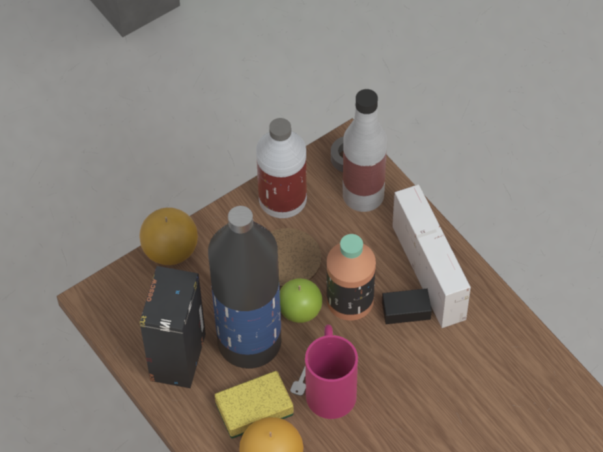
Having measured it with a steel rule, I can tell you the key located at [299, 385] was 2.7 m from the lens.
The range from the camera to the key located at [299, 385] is 2.7 m.
